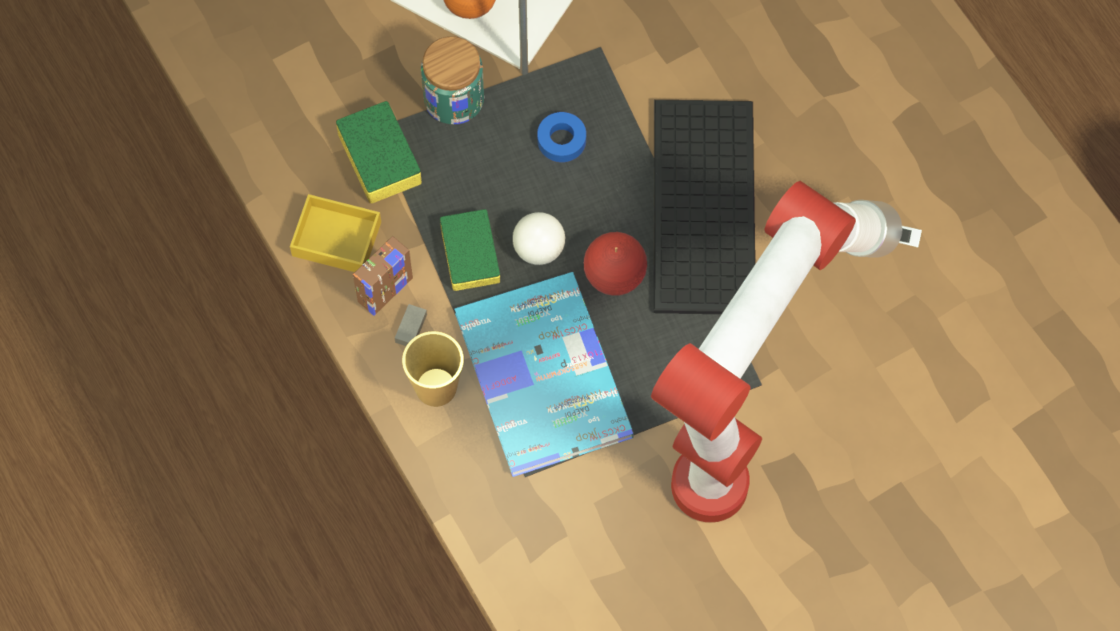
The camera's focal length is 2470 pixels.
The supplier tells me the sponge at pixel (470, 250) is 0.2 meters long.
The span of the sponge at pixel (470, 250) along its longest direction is 0.2 meters.
